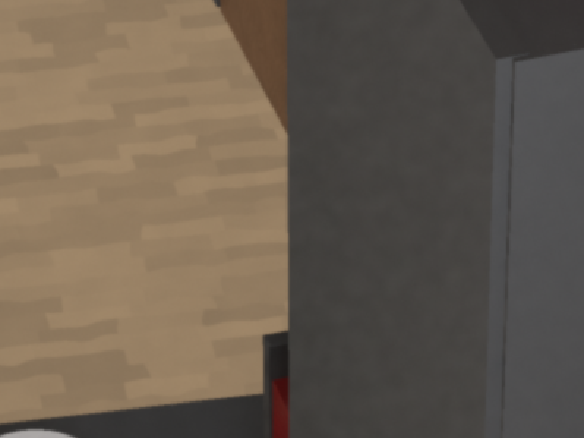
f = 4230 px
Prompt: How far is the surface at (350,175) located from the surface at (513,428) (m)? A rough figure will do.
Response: ~0.2 meters.

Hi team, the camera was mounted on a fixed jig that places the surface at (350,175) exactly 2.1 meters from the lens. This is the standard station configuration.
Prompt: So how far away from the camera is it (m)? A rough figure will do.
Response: 2.1 meters.

